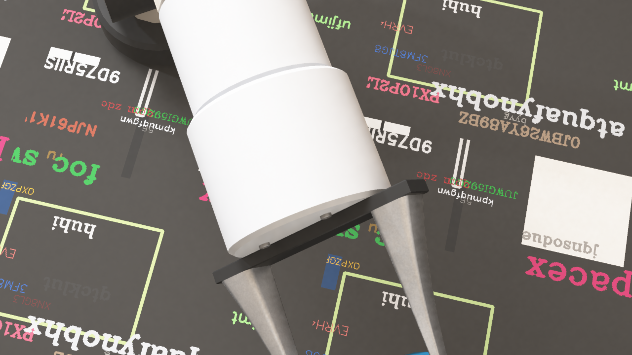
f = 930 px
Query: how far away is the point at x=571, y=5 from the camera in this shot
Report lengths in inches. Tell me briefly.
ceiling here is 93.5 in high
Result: The point at x=571, y=5 is at a depth of 32 in.
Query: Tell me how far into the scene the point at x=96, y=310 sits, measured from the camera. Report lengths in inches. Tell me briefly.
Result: The camera is separated from the point at x=96, y=310 by 28 in.
